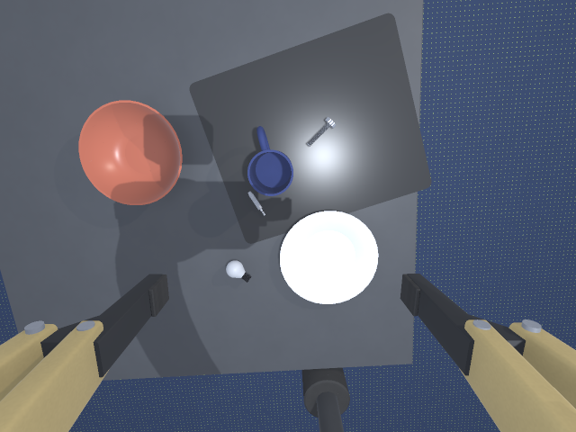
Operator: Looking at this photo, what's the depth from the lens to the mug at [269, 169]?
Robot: Looks like 49.3 cm.
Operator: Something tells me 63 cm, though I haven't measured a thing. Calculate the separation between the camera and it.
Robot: It's about 49.3 cm away.
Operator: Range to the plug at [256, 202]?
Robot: Depth: 50.1 cm.
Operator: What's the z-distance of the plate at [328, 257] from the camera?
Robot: 52.6 cm from the camera.
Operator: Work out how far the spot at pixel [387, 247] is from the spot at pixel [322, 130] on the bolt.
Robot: approx 23.4 cm
